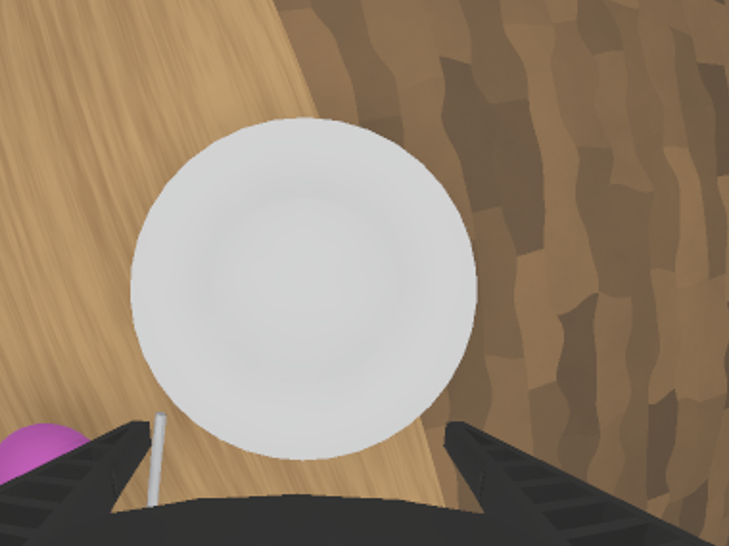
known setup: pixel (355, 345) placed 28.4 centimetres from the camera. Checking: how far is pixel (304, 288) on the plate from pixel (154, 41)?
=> 17.4 centimetres
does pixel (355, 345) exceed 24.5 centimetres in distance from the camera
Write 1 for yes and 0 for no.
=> 1
